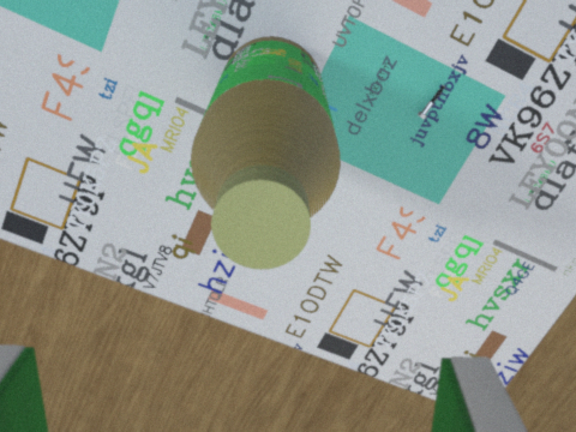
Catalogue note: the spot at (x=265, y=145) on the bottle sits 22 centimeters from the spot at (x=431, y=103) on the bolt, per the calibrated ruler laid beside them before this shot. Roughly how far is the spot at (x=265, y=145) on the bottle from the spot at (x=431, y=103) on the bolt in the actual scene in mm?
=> 220 mm.
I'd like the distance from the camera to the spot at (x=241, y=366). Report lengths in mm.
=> Approx. 2012 mm.
